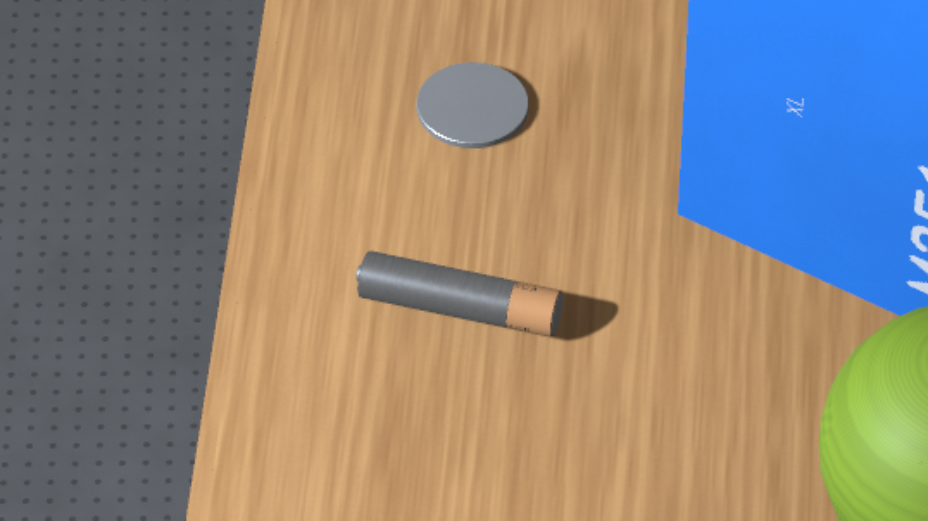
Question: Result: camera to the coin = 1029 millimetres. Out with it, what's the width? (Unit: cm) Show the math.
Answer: Depth = 102.9 cm (from the question)
Endpoints: (418, 105), (528, 105)
Size in pixels = 528 - 418 = 110 px
Focal length ≈ 4520 px
Actual size = depth × size in pixels / focal length = 102.9 × 110 / 4520 = 2.5 cm
